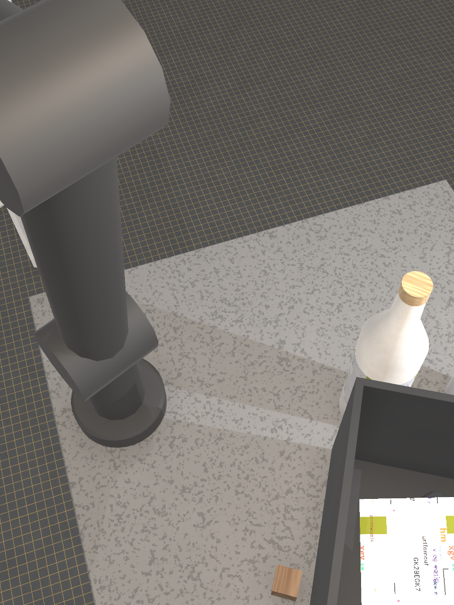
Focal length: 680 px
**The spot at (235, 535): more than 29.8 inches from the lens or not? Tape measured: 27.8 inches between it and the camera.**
no

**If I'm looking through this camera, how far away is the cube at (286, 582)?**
That's 25.9 inches.

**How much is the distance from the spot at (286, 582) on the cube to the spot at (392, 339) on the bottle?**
It comes to 10.2 inches.

